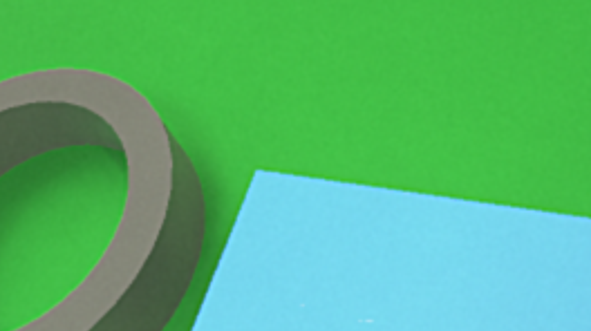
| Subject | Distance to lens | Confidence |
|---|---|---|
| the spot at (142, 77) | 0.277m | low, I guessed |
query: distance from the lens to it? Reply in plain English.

Its depth is about 0.292m.

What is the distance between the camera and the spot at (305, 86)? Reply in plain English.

0.269m.

